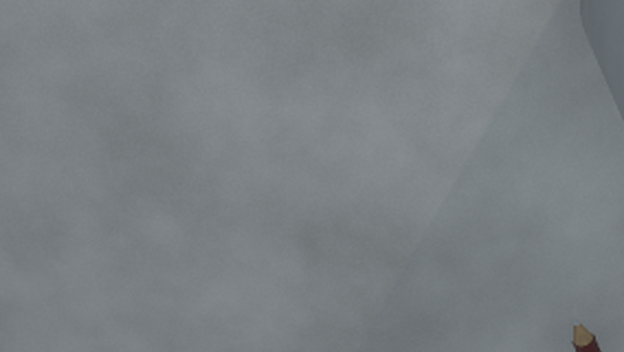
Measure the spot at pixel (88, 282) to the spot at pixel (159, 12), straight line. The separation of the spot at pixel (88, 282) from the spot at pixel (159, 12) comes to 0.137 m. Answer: 0.137 m
